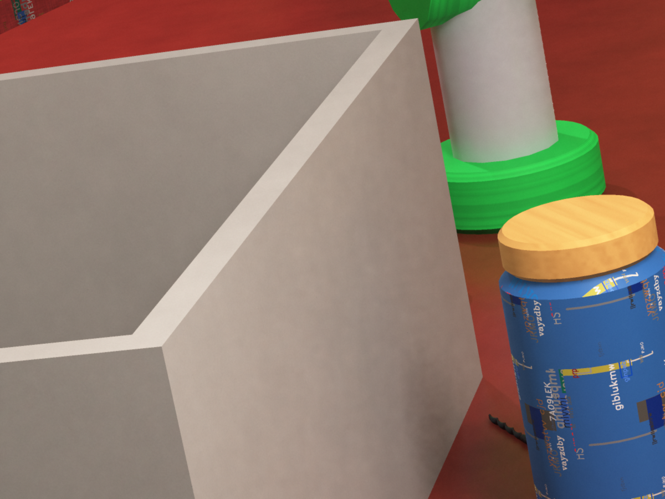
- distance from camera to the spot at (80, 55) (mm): 2046
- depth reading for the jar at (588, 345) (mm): 941
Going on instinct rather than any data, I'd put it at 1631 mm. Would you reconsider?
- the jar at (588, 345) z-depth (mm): 941
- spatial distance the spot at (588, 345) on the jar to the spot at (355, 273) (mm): 101
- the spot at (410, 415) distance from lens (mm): 1048
